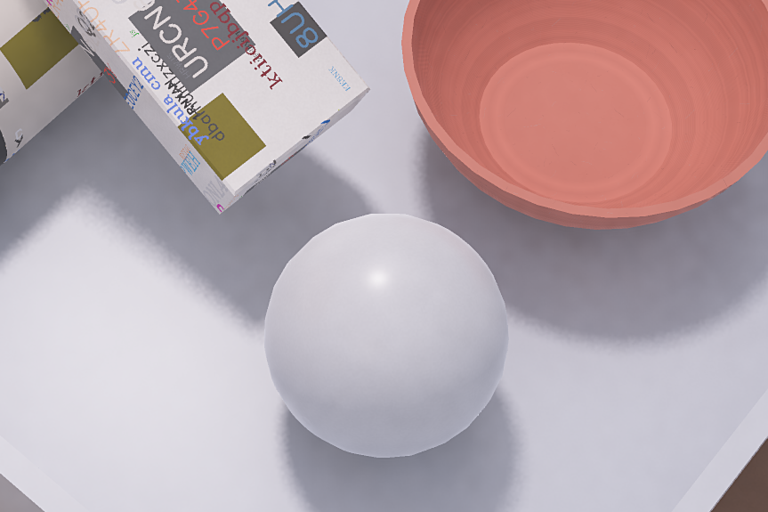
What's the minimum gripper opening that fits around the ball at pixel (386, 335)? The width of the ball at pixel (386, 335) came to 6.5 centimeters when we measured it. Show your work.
Physical size ≈ 6.5 cm (as stated)
Answer: 6.5 cm
